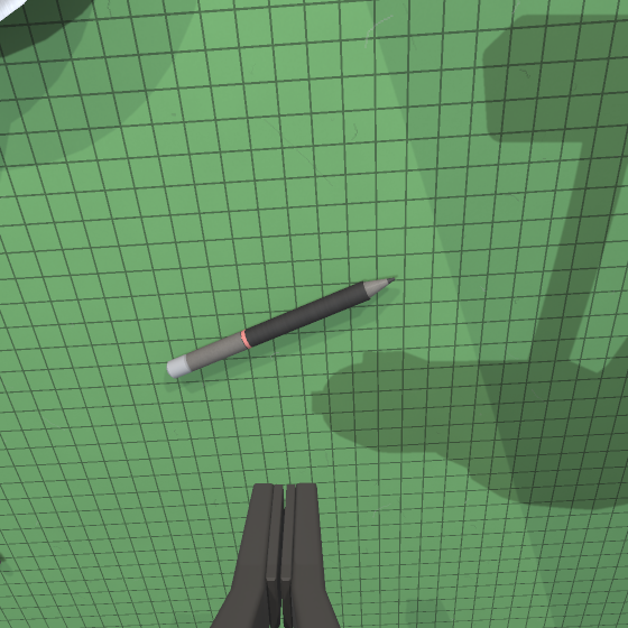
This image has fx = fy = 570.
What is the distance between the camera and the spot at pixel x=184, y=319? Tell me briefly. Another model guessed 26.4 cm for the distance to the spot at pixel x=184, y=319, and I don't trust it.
Looks like 22.3 cm.
